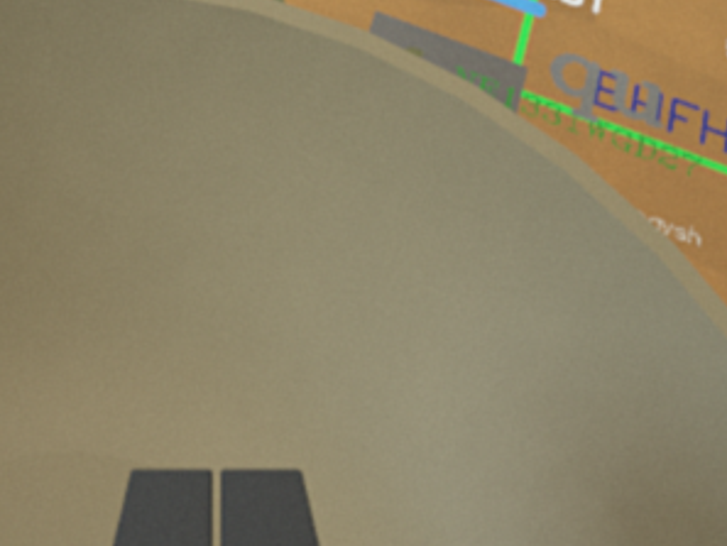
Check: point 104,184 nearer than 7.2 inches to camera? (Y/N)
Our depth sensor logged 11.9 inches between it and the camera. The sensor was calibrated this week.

N

